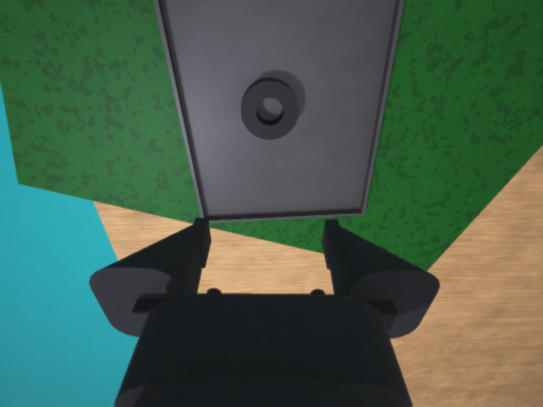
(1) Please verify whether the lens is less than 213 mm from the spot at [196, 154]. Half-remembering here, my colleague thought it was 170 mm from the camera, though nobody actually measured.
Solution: No.
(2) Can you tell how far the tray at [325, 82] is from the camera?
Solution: 338 mm or so.
